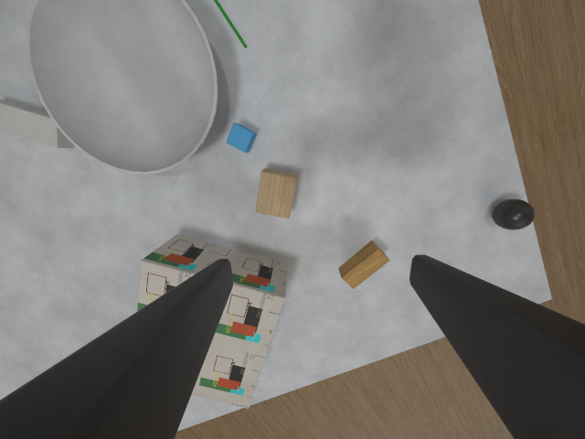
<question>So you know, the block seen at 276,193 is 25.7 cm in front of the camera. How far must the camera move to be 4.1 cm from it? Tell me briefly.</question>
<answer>It works out to 21.6 cm.</answer>
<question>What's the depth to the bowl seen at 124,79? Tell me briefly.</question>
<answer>Depth: 25.1 cm.</answer>
